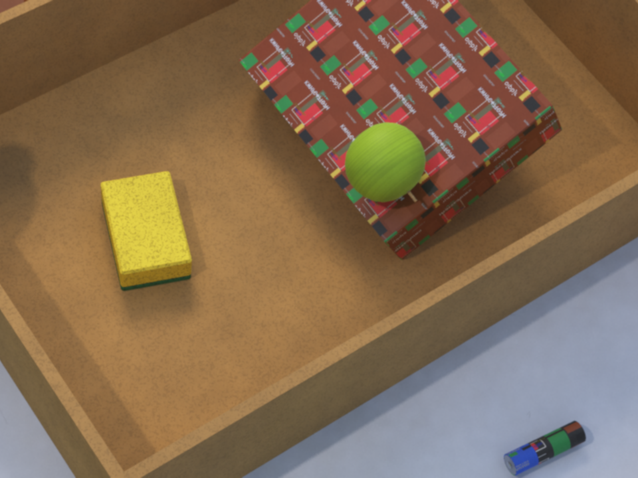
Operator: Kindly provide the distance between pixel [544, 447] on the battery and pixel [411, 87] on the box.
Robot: 31 cm
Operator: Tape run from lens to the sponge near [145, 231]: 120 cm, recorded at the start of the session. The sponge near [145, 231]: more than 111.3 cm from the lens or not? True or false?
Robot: true
